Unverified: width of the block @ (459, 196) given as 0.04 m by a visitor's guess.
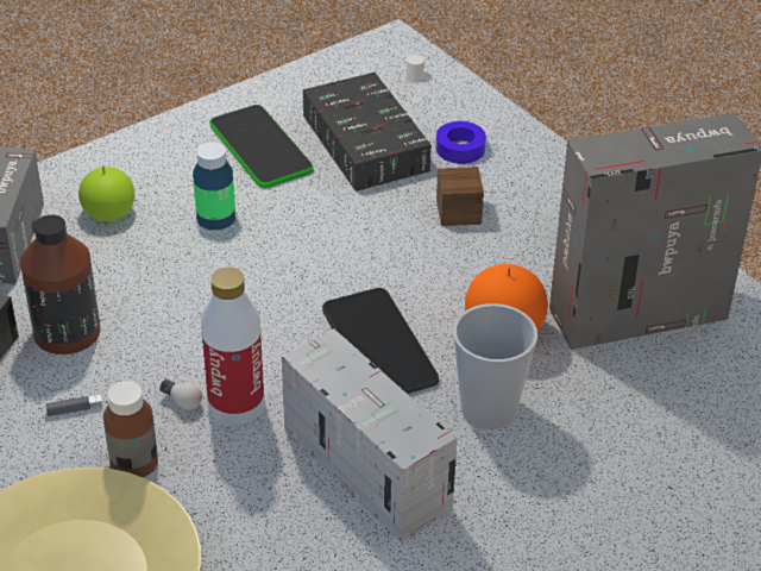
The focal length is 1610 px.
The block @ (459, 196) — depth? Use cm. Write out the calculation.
Real size ≈ 5.0 cm
Edge pixels: (436, 196), (483, 196)
Size in pixels = 483 - 436 = 47 px
Distance from the camera = focal length · real size / size in pixels = 1610 · 5.0 / 47 = 171.3 cm
